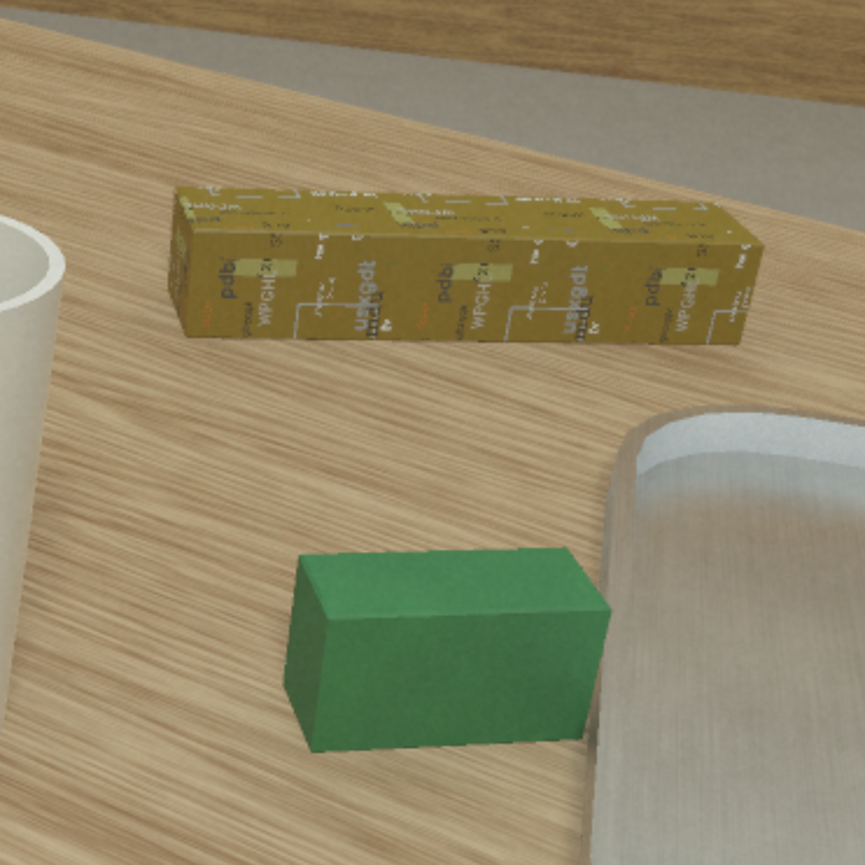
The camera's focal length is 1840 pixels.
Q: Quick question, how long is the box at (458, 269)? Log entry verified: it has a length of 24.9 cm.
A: 24.9 cm
